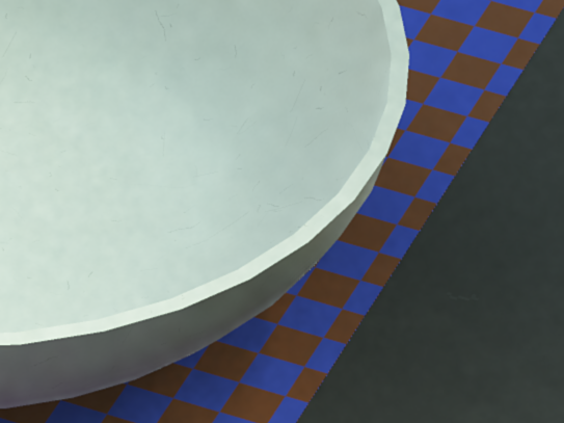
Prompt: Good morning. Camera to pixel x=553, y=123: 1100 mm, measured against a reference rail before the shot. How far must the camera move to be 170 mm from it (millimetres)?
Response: That would be 930 mm.

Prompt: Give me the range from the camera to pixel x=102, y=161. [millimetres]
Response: 1081 mm from the camera.

